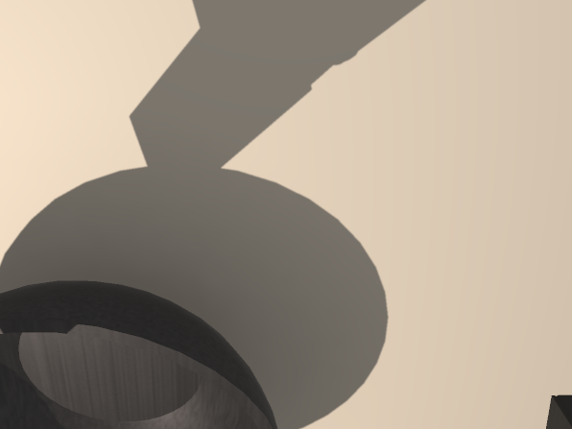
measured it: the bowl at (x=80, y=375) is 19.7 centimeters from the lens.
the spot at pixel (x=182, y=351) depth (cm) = 13.9
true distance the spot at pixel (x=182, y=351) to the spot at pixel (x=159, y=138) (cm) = 5.3
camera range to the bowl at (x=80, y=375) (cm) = 19.7
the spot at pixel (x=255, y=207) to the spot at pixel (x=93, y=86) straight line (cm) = 5.1
